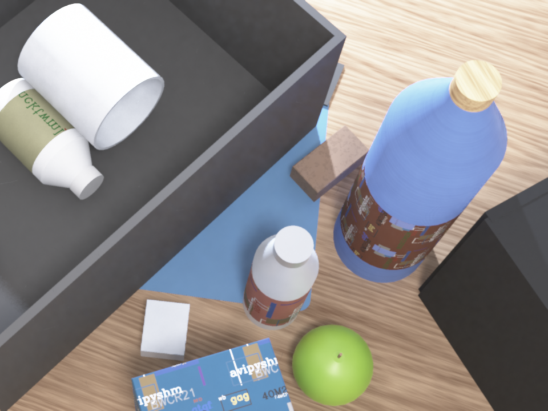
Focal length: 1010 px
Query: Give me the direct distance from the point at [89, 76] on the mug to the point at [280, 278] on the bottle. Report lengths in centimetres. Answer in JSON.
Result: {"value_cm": 24.6}
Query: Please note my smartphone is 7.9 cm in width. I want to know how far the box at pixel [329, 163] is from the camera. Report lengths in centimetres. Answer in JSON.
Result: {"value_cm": 93.8}
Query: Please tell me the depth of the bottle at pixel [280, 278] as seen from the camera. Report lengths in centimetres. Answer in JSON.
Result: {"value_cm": 78.6}
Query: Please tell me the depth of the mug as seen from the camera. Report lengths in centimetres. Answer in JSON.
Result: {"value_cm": 87.1}
